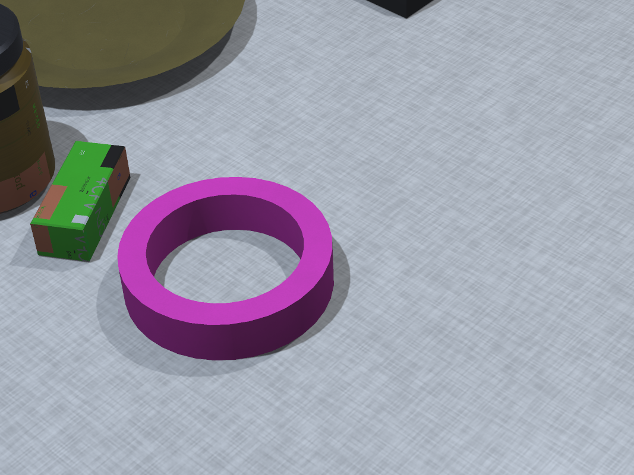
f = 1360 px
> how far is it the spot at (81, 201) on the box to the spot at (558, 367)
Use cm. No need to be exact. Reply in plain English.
In the real scene, the spot at (81, 201) on the box and the spot at (558, 367) are separated by 25 centimetres, point to point.
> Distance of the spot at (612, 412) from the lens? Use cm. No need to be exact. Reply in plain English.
The spot at (612, 412) sits 60 centimetres from the camera.
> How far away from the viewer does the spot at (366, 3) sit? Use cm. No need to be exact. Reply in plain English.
Seen from the camera, the spot at (366, 3) lies at a depth of 84 centimetres.
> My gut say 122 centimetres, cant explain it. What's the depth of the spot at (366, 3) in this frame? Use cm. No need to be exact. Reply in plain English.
The distance between the lens and the spot at (366, 3) is 84 centimetres.
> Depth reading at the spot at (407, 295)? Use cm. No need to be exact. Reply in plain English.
The camera is separated from the spot at (407, 295) by 66 centimetres.
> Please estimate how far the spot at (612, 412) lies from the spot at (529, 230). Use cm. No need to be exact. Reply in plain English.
The Euclidean distance from the spot at (612, 412) to the spot at (529, 230) measures 12 centimetres.
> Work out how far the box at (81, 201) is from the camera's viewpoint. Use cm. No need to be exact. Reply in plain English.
The camera sees the box at (81, 201) at a depth of 68 centimetres.
